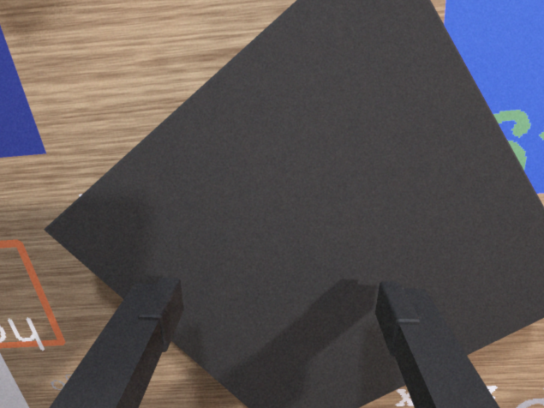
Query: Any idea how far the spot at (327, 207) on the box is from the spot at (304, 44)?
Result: 51 mm
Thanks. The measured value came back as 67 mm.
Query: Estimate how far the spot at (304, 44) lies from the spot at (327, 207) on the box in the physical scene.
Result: 67 mm
